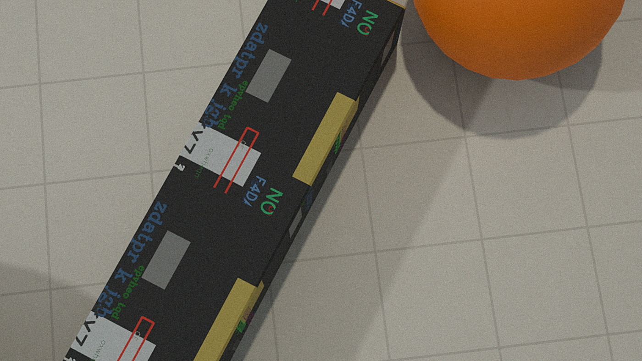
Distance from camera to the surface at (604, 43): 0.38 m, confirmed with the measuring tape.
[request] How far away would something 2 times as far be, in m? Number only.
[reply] 0.76
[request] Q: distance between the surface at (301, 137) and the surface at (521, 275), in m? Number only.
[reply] 0.1
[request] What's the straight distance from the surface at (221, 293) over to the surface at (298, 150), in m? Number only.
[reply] 0.06
